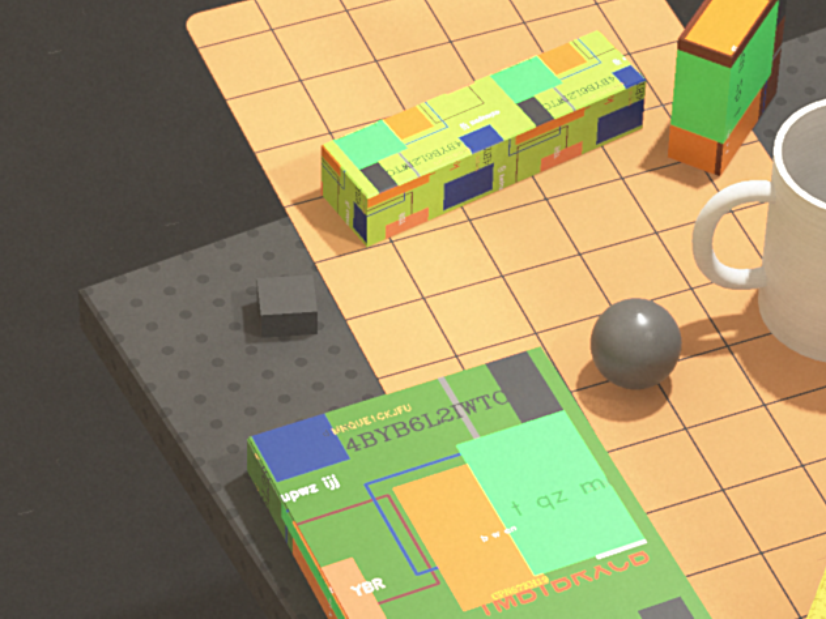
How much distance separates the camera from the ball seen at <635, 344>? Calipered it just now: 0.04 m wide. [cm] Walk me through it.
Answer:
Real size ≈ 4.0 cm, as given
Opposite edges: (590, 343), (681, 343)
Apparent size = 681 - 590 = 91 px
Focal length ≈ 4180 px
Distance = focal length * real size / apparent size = 4180 * 4.0 / 91 = 183.7 cm
